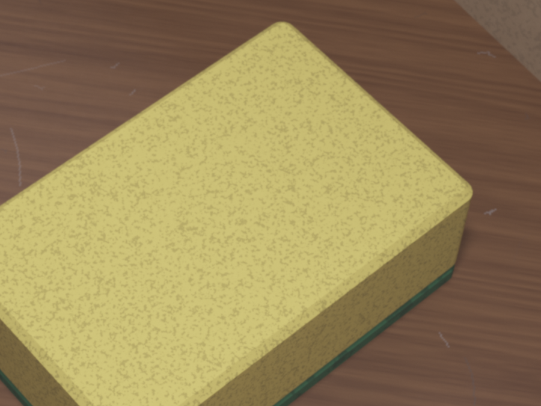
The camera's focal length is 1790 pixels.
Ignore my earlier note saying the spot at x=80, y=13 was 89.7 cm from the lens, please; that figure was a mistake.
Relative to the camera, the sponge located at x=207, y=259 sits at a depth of 41.6 cm.
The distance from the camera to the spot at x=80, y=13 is 50.7 cm.
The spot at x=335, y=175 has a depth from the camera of 43.1 cm.
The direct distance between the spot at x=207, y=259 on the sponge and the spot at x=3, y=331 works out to 5 cm.
